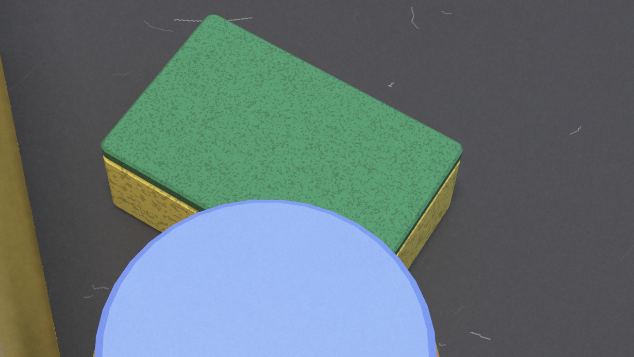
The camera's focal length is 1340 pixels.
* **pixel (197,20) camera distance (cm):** 53.2
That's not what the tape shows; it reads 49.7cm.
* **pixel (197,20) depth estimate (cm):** 49.7
